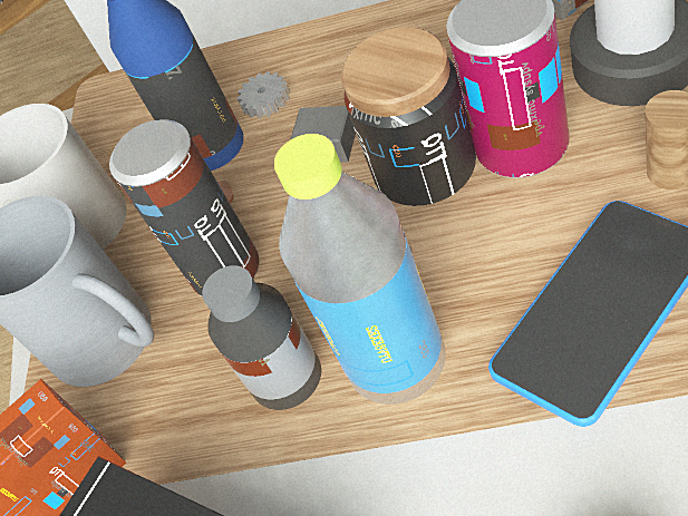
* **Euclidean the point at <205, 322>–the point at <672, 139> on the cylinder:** 32.9 cm.
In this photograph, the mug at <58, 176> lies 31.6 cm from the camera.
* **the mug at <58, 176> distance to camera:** 31.6 cm.
